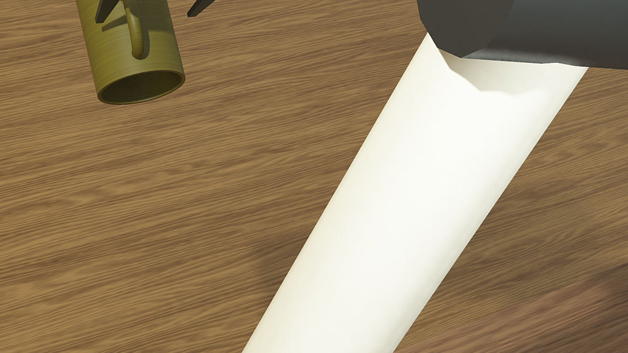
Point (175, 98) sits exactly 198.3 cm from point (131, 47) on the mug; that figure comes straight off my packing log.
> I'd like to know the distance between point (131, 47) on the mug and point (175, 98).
198.3 cm
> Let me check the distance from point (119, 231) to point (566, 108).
134 cm
